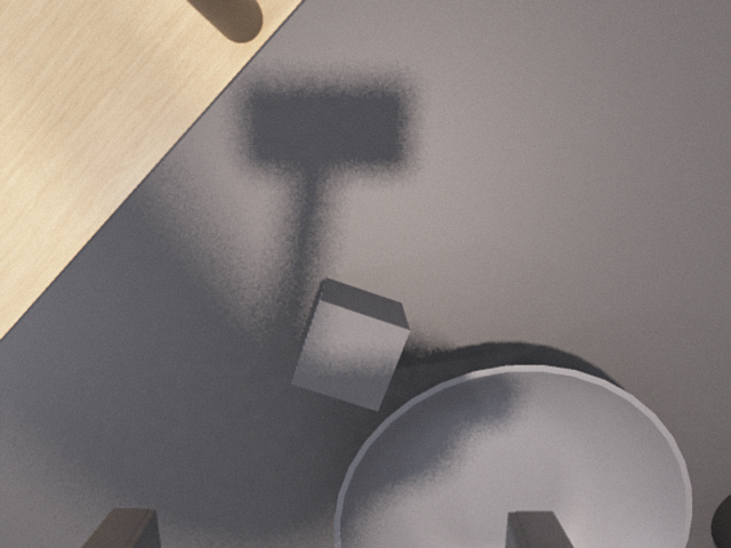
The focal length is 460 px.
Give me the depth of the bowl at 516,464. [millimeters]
259 millimeters

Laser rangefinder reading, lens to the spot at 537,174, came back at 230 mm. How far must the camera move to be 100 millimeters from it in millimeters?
130 millimeters

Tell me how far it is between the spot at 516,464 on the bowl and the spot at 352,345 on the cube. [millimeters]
132 millimeters

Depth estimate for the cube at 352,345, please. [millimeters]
205 millimeters

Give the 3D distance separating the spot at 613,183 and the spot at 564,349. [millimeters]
90 millimeters

